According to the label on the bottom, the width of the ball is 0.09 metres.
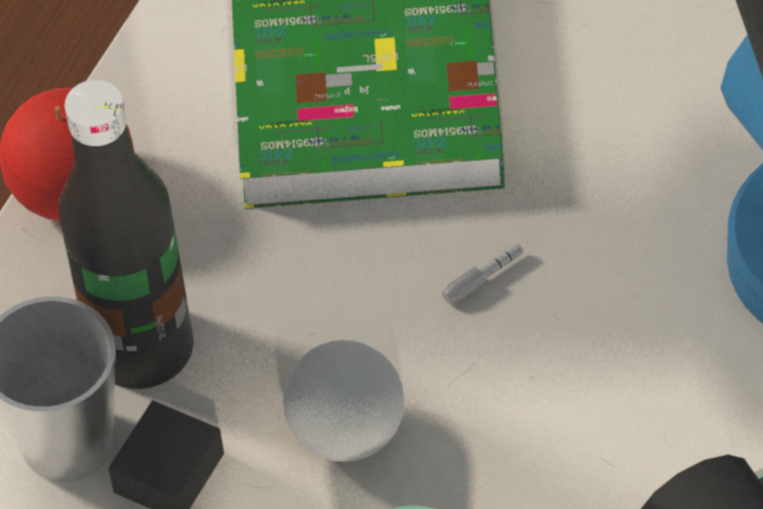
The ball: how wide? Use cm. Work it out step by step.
Physical size ≈ 9.0 cm (given)
There's nothing to calculate: the width is 9.0 cm.
